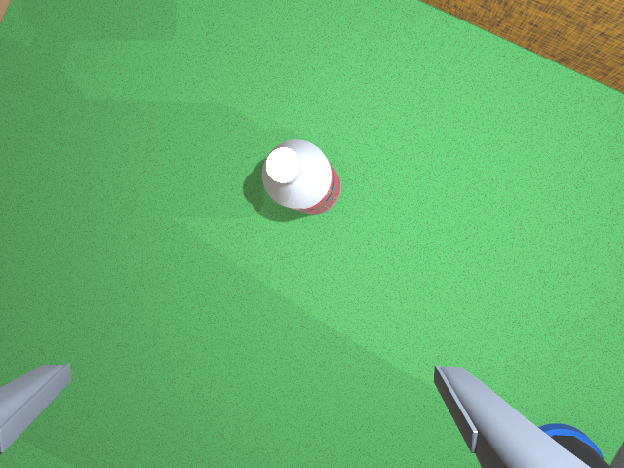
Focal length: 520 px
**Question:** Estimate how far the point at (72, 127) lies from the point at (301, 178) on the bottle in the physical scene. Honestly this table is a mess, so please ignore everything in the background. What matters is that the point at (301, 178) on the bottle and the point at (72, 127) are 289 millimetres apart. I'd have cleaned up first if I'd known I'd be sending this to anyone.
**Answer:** 289 millimetres

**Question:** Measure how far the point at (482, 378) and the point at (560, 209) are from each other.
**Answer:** 162 millimetres

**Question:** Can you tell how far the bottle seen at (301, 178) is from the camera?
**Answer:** 343 millimetres

